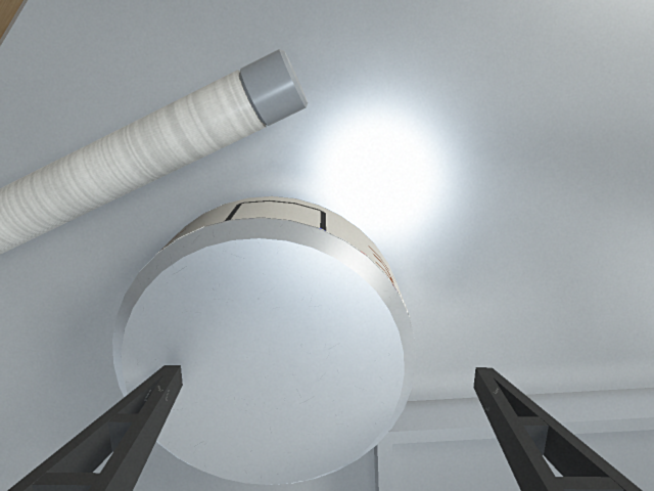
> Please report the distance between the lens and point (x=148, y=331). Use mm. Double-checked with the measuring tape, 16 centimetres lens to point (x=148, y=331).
160mm
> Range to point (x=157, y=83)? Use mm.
About 178mm
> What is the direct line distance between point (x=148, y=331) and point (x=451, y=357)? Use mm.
About 132mm
